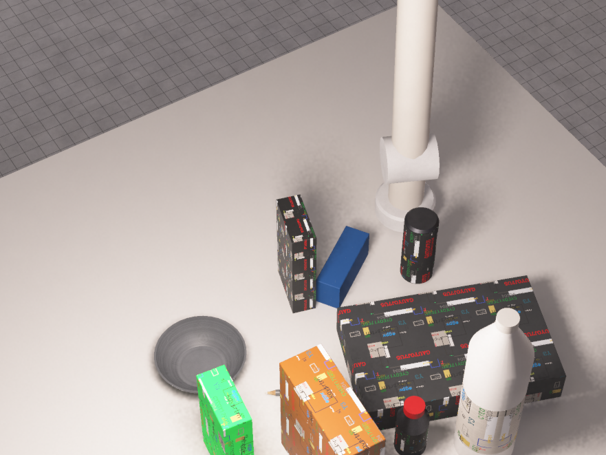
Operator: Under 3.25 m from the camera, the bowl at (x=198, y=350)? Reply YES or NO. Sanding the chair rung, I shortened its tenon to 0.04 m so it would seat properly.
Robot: YES.
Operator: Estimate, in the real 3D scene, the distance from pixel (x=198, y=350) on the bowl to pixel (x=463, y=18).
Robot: 1.94 m.
